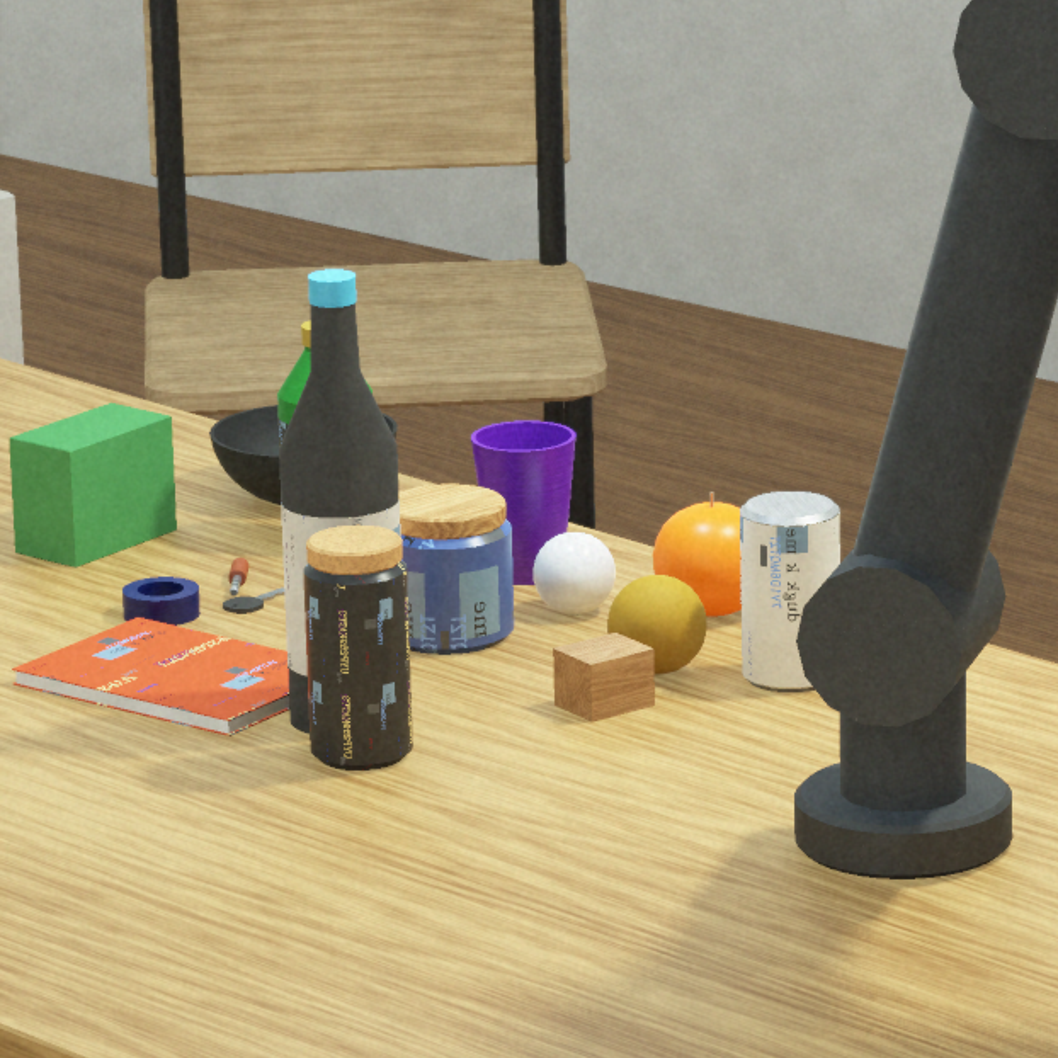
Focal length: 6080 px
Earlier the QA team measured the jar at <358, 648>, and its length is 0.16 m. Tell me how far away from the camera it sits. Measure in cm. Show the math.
Physical size ≈ 16.0 cm (as stated)
Edges: (353, 526), (362, 769)
Apparent size = √((362 − 353)² + (769 − 526)²) = 243 px
Distance = focal length × physical size ÷ apparent size = 6080 × 16.0 ÷ 243 = 400.3 cm
